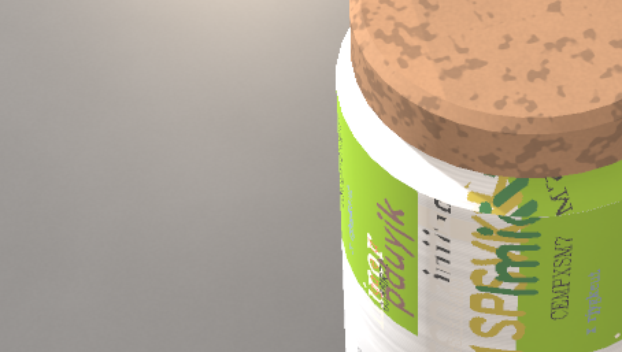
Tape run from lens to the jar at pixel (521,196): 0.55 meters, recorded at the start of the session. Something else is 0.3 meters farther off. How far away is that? 0.85 meters.
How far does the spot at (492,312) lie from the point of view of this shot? About 0.575 meters.
